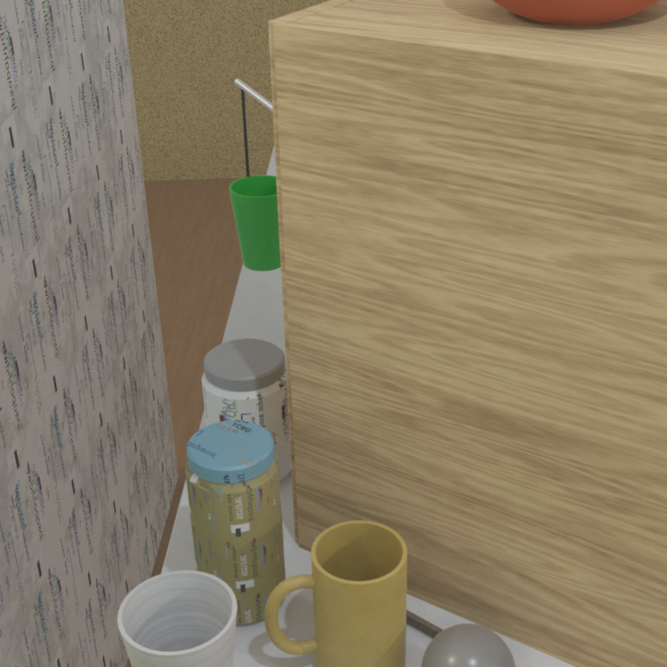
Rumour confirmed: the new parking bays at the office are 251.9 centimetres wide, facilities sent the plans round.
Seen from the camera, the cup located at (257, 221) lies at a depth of 116.3 centimetres.
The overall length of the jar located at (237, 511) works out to 16.1 centimetres.
